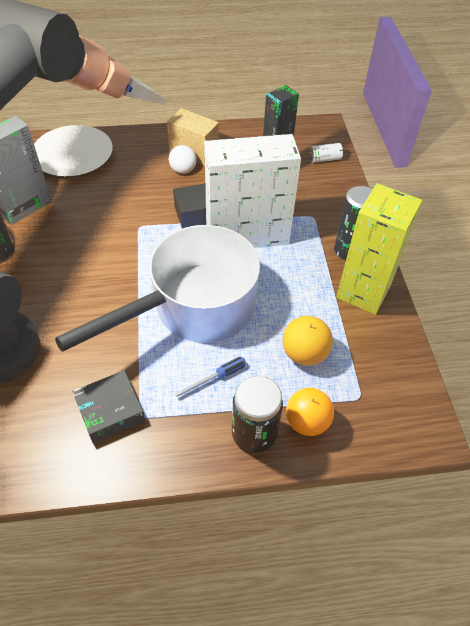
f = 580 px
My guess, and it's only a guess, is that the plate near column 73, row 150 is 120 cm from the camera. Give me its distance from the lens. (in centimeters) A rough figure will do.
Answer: approximately 119 cm
